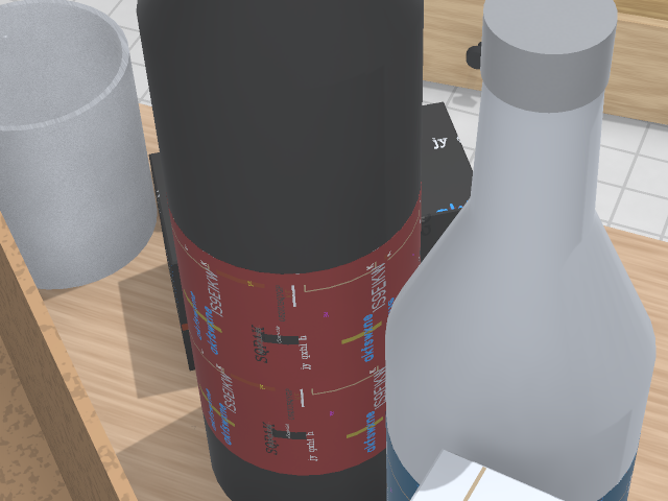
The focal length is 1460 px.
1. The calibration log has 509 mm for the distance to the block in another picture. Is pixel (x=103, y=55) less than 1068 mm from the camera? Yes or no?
yes
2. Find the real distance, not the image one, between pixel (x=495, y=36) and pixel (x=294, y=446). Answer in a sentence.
It comes to 256 mm.
